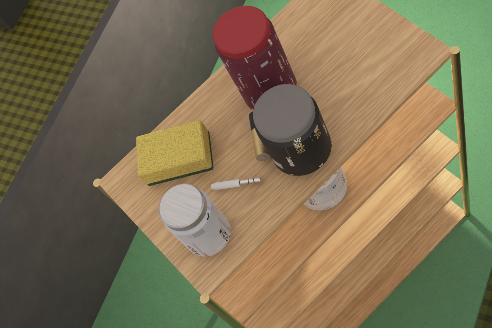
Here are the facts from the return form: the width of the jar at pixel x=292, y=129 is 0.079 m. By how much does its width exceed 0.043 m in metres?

0.036 m.

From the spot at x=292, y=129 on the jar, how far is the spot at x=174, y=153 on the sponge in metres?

About 0.195 m.

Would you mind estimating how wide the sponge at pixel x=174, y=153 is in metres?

About 0.069 m.

